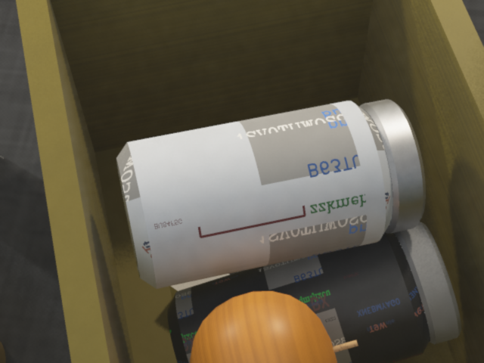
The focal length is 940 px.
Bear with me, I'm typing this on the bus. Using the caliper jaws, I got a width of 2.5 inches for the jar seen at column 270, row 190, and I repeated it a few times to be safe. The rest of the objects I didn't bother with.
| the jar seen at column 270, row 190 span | 5 inches |
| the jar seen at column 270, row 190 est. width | 2.5 inches |
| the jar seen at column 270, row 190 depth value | 15.2 inches |
